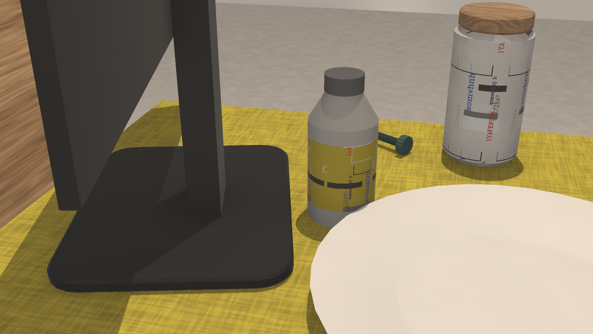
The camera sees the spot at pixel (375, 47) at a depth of 3992 mm.
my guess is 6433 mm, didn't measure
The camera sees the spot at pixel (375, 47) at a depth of 3992 mm.
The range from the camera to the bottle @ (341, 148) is 477 mm.
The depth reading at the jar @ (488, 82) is 565 mm.
